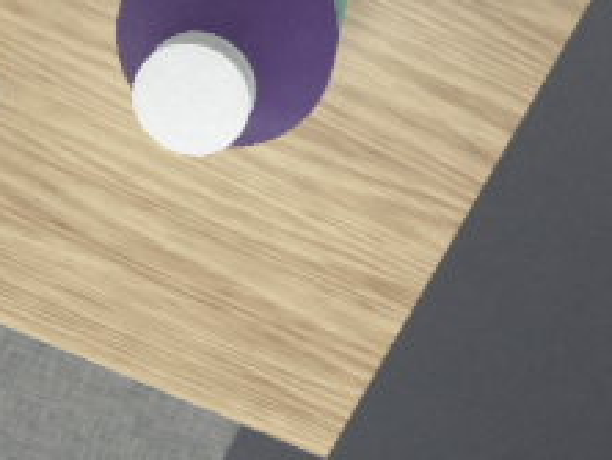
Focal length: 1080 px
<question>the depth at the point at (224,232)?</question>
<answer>51.6 centimeters.</answer>
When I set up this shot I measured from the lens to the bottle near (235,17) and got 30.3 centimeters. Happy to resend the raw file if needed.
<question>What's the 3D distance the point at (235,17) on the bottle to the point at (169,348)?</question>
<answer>27.2 centimeters.</answer>
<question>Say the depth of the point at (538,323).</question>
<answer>119.8 centimeters.</answer>
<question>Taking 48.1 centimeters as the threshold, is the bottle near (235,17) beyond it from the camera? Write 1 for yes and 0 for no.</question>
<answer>0</answer>
